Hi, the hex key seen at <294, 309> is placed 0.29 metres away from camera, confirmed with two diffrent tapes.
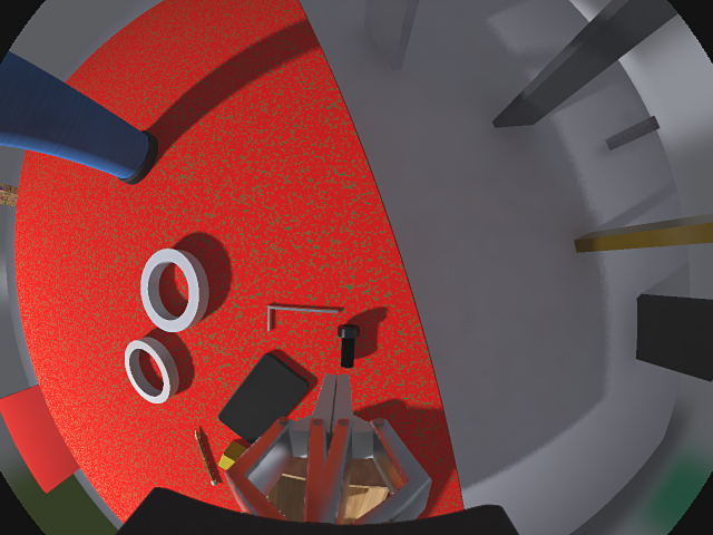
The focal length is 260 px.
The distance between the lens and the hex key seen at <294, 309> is 0.29 metres.
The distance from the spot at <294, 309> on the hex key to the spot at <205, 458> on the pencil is 0.31 metres.
